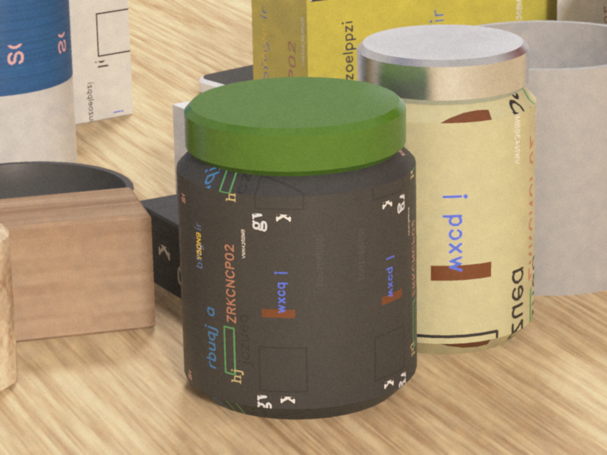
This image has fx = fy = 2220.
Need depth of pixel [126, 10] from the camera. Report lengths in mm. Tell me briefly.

The depth is 1050 mm.

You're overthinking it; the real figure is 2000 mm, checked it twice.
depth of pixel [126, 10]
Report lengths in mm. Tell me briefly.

Depth: 2000 mm.

